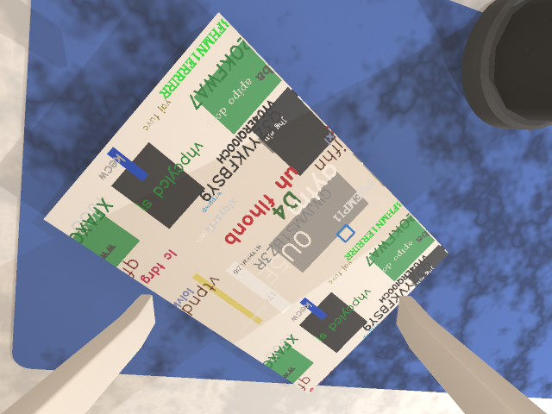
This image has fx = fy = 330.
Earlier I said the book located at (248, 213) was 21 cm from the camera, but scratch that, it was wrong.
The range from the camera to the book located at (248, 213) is 20.5 cm.
